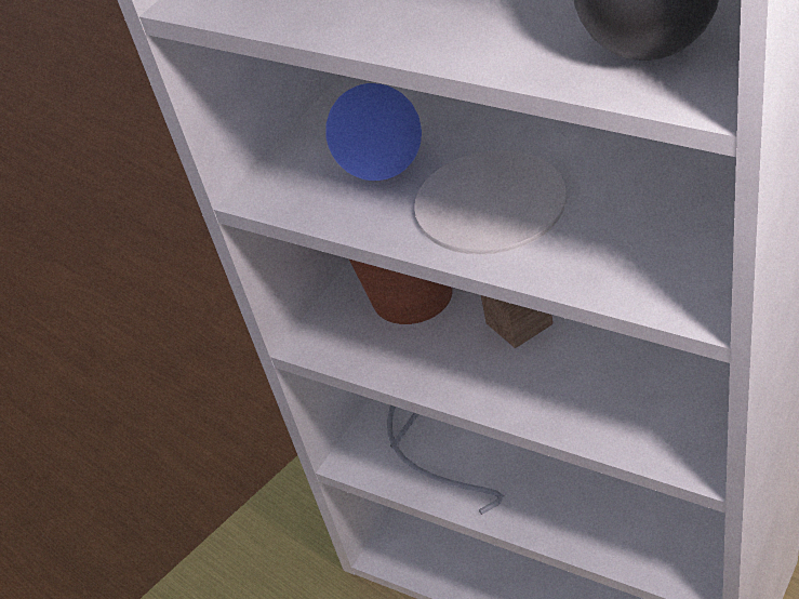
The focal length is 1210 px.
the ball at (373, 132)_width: 6 cm.
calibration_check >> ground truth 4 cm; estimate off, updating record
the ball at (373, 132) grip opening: 4 cm.
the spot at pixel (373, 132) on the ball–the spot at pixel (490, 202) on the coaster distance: 6 cm.
